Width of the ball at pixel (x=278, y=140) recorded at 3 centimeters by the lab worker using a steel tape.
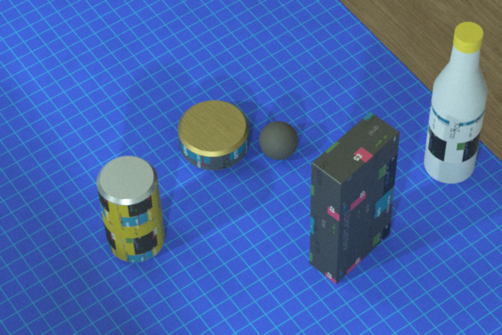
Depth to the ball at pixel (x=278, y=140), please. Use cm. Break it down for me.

Physical span ≈ 3.0 cm, as given
Opposite edges: (265, 127), (292, 154)
Apparent span = √((292 − 265)² + (154 − 127)²) = 38 px
Focal length ≈ 1440 px
Distance = focal length × physical span / apparent span = 1440 × 3.0 / 38 = 113.7 cm
